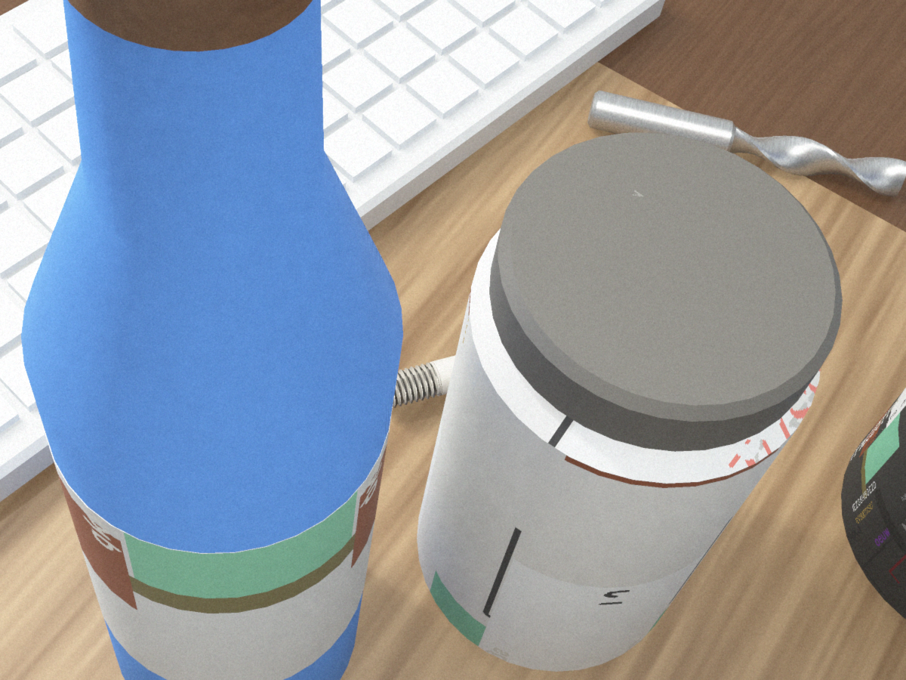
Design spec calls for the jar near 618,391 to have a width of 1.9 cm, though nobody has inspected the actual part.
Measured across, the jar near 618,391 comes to 6.3 cm.
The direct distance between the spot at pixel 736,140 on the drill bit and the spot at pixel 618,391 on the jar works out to 22.2 cm.
